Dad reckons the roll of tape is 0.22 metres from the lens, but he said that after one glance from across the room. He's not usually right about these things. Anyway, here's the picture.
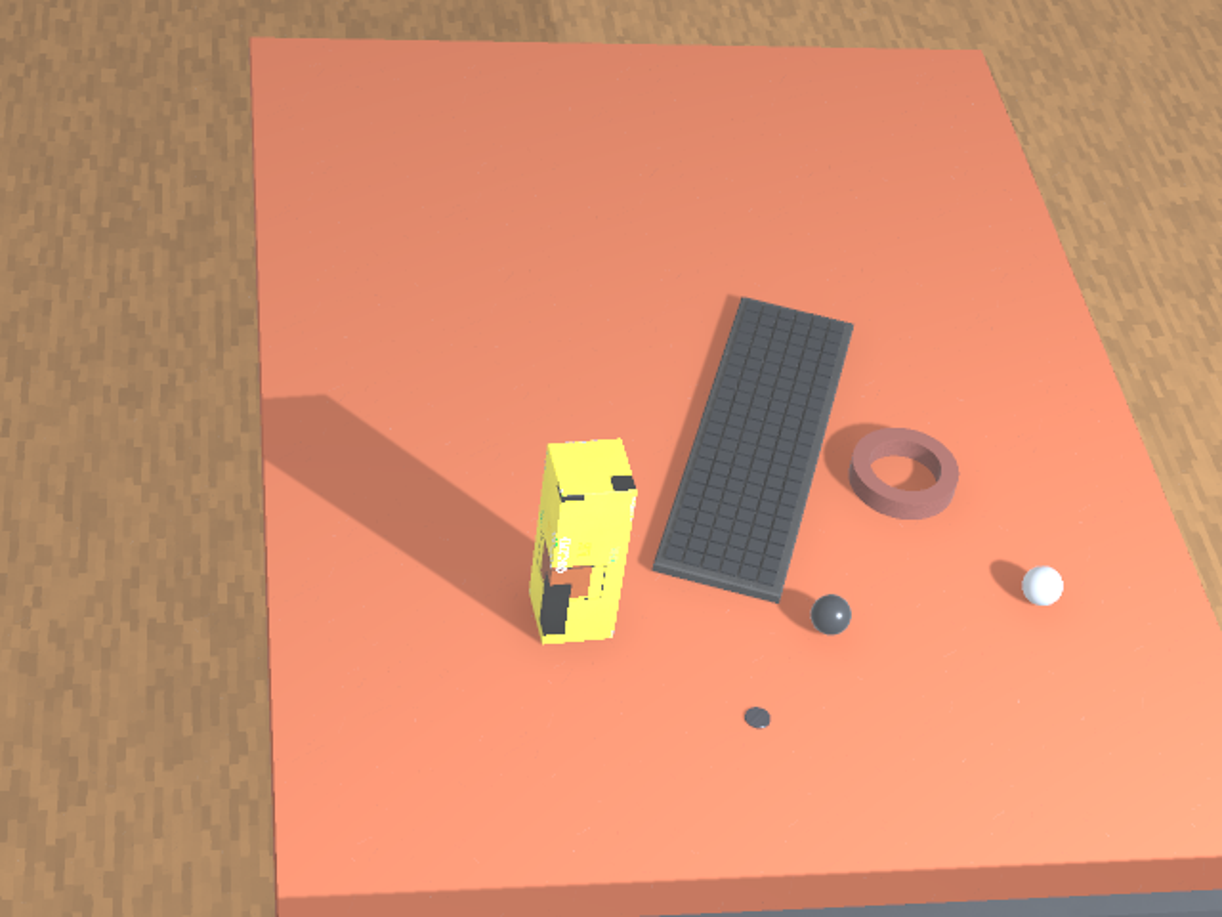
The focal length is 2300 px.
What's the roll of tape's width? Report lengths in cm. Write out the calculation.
Distance from the camera ≈ 239.3 cm
Opposite edges: (852, 456), (953, 490)
Apparent size = √((953 − 852)² + (490 − 456)²) = 107 px
Actual size = distance from the camera × apparent size / focal length = 239.3 × 107 / 2300 = 11.1 cm
